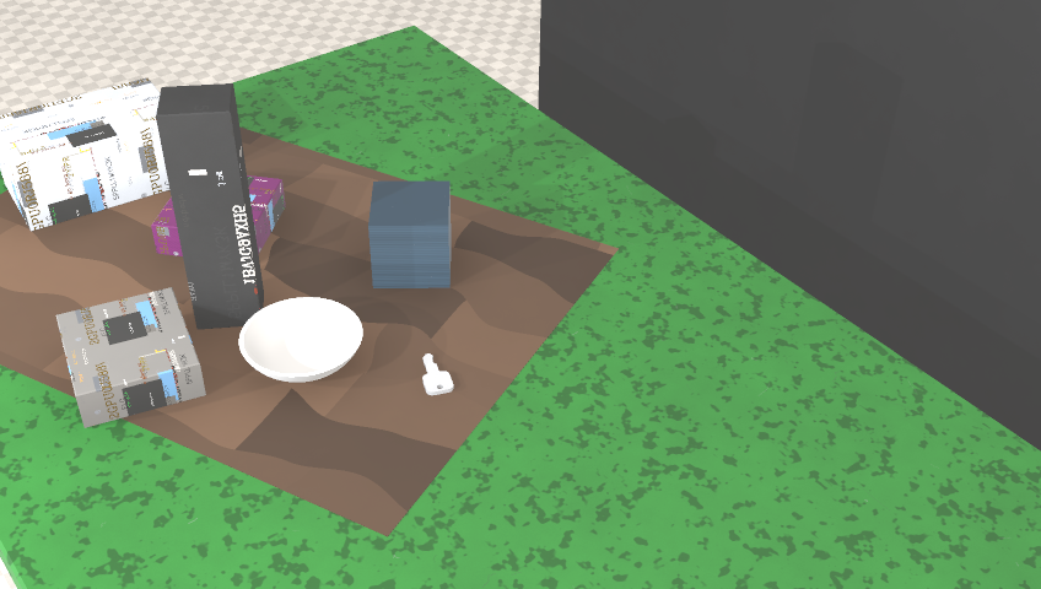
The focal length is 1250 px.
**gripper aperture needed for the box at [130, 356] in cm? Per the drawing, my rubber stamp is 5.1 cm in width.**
My estimate is 7.6 cm.

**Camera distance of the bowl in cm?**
It's 84.7 cm away.

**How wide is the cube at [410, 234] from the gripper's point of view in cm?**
My estimate is 5.6 cm.

